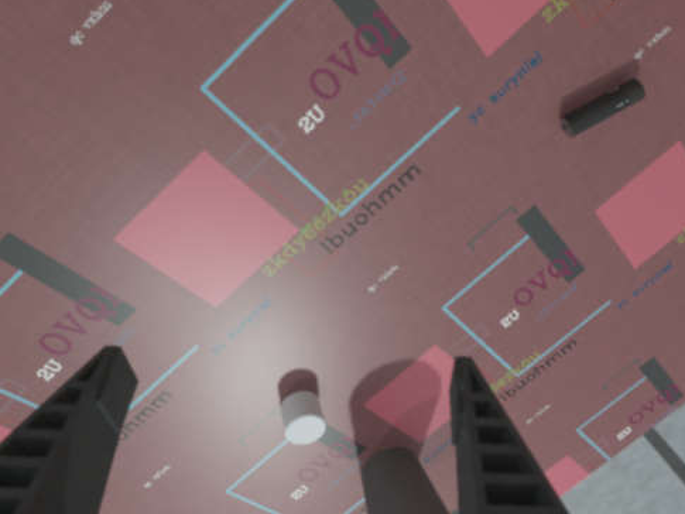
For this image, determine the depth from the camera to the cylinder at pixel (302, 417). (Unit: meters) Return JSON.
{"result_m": 0.402}
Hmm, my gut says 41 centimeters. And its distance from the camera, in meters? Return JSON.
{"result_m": 0.402}
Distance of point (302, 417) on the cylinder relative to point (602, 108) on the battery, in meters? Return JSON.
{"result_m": 0.274}
